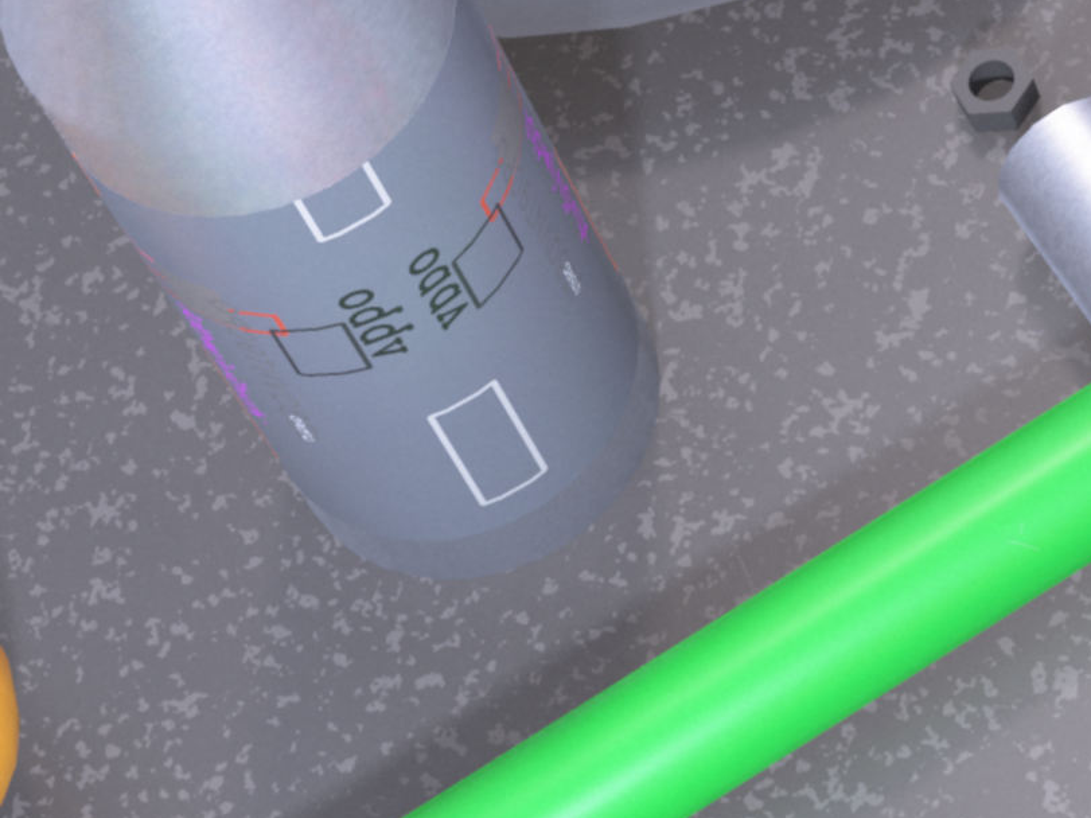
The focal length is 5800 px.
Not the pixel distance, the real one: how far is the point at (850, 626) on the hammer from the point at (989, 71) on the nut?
About 118 millimetres
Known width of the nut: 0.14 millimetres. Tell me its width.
About 13 millimetres, going by the photo. Is 0.14 millimetres a typo?
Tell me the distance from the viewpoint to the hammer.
About 941 millimetres
